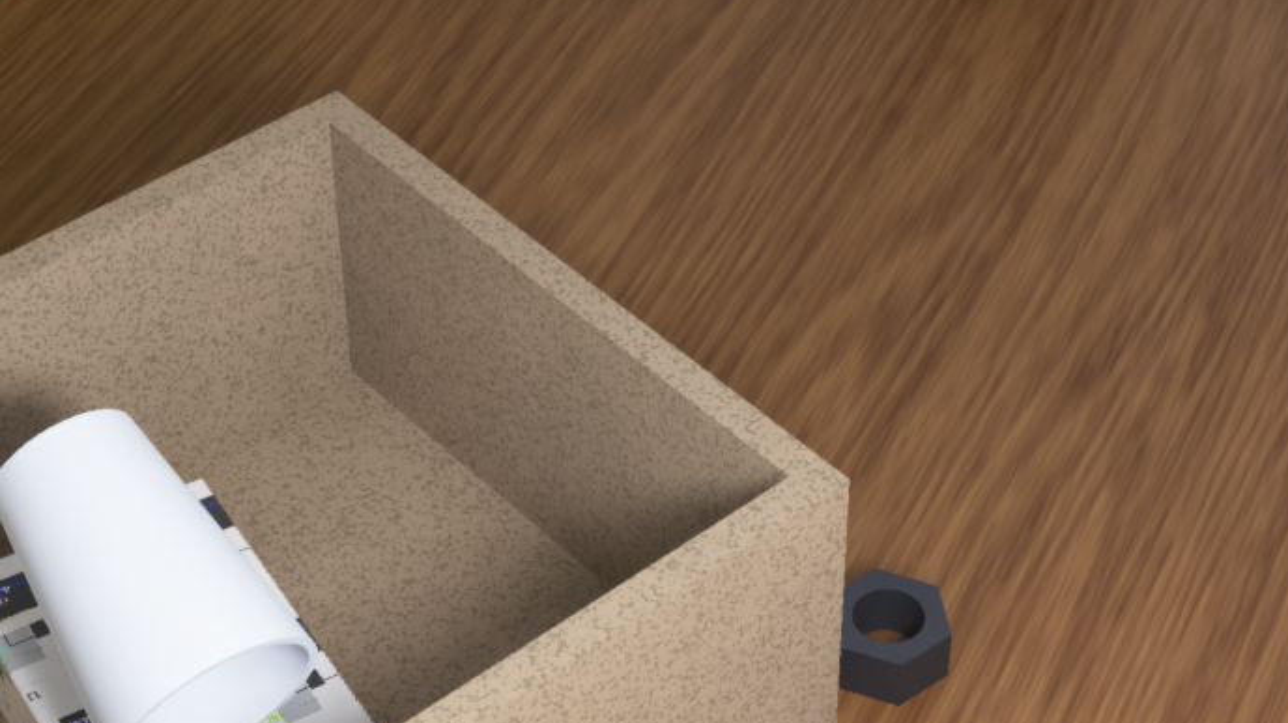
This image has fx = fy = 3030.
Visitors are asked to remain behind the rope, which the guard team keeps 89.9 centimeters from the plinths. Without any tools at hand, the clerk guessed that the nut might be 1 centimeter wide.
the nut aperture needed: 3.6 centimeters
